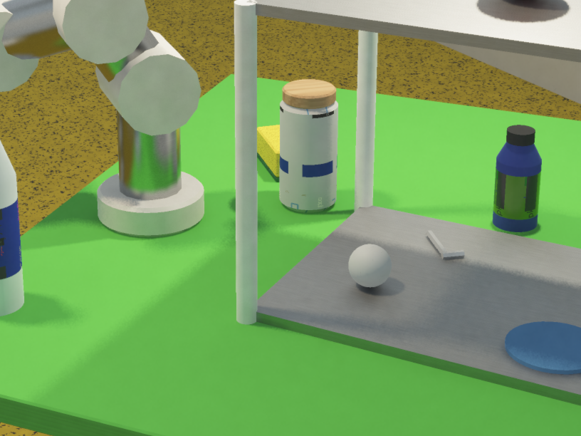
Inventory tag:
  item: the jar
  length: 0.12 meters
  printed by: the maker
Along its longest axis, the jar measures 0.12 meters.
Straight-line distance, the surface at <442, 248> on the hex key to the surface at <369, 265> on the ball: 0.1 meters.
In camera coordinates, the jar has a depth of 1.31 meters.
